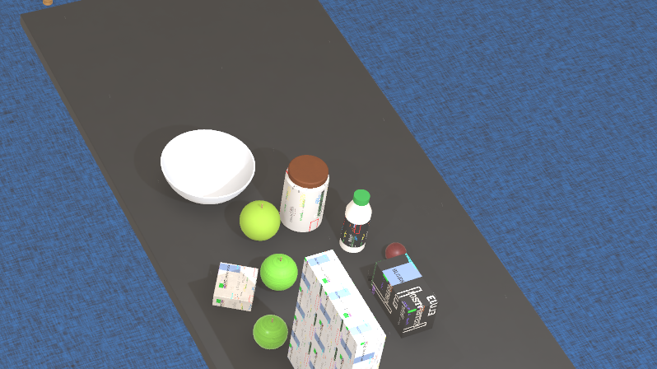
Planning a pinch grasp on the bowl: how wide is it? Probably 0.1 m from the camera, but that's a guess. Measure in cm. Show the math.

Depth ~ 339.1 cm
Edge pixels: (161, 166), (254, 166)
Size in the image = 254 - 161 = 93 px
Focal length ~ 1780 px
Physical size = depth * size in the image / focal length = 339.1 * 93 / 1780 = 17.7 cm
